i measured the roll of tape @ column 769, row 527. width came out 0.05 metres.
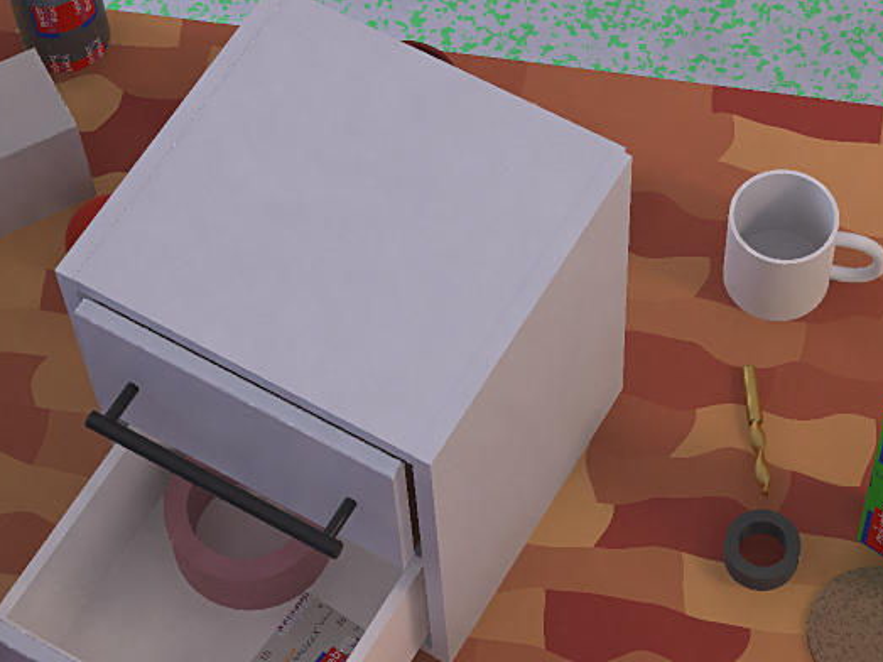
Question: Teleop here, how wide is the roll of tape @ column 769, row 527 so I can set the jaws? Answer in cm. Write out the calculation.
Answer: True size = 5.0 cm (as stated)
No estimate is needed, so the answer is 5.0 cm.
